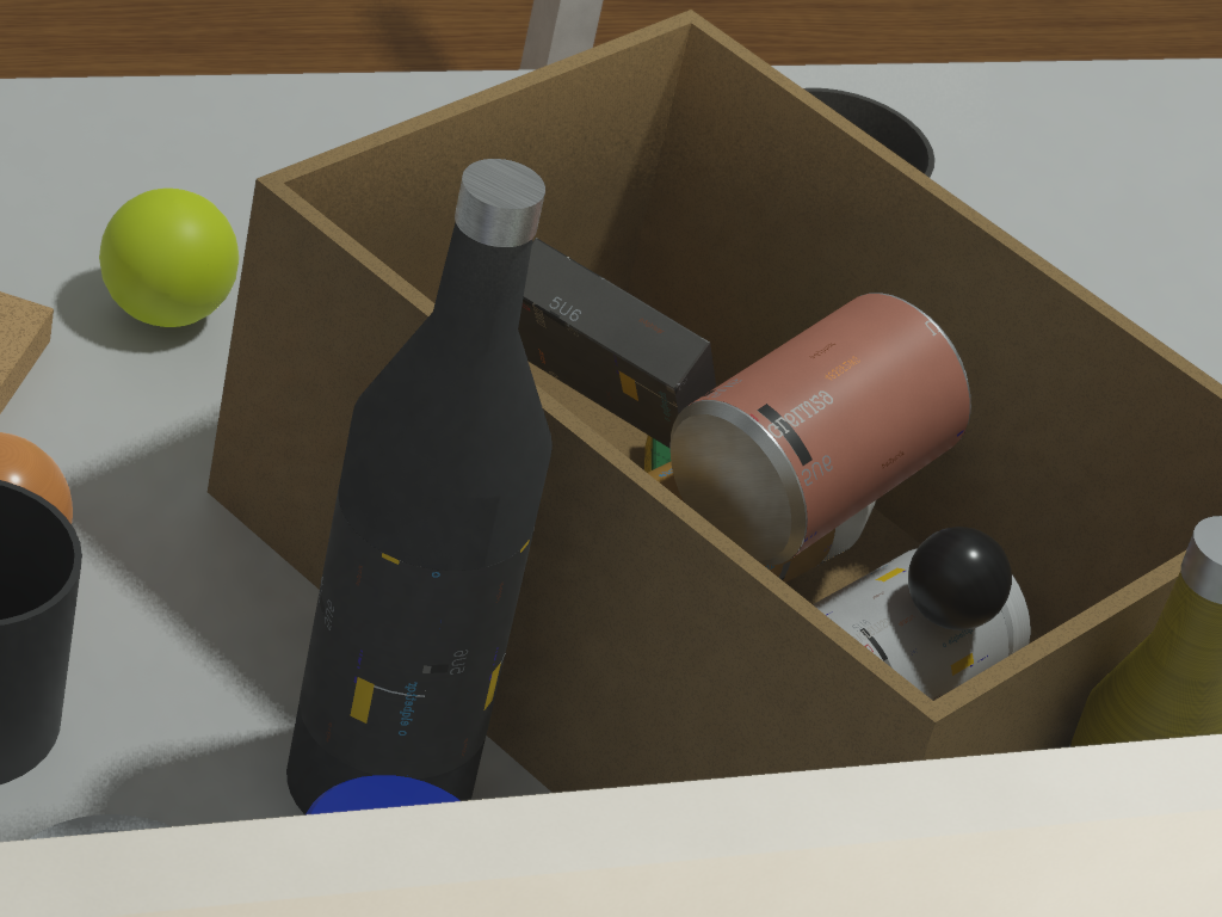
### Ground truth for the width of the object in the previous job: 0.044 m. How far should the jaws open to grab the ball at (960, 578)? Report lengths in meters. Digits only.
0.04

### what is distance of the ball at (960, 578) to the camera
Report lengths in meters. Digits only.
1.49

